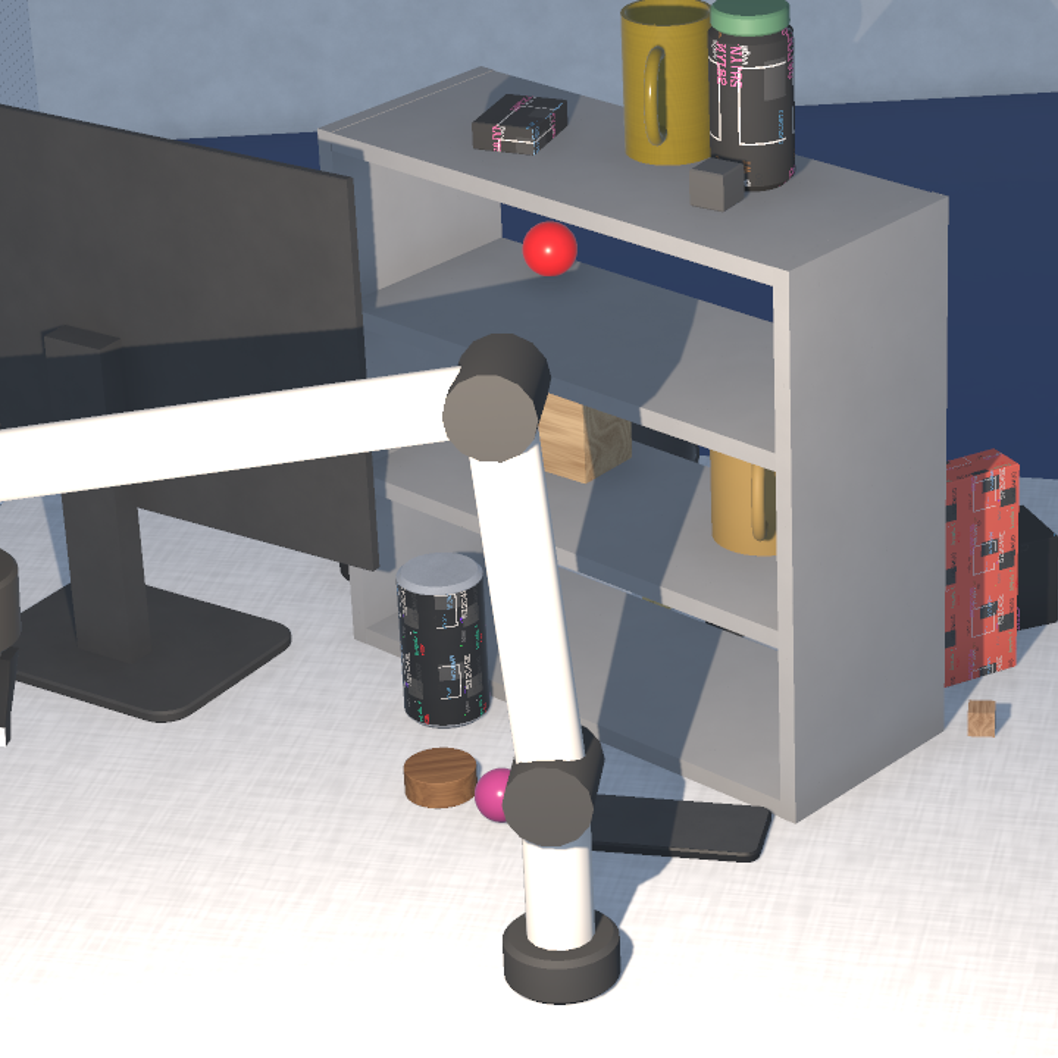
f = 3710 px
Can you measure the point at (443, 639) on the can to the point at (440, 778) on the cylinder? Approx. 12 cm.
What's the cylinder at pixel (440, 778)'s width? Approx. 5 cm.
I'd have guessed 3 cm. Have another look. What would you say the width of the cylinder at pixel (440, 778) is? Approx. 5 cm.
